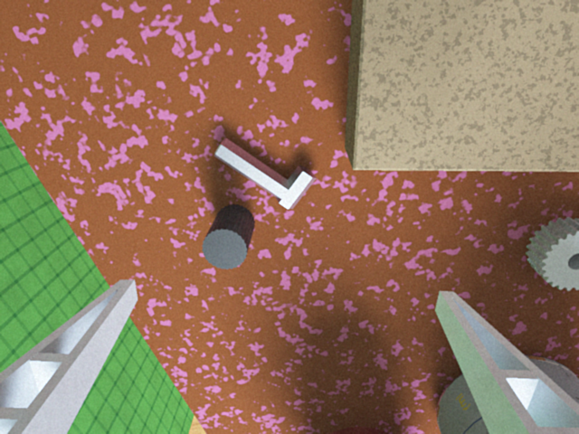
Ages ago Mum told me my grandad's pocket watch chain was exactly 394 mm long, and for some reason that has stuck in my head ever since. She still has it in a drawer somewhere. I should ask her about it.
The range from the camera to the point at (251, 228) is 170 mm.
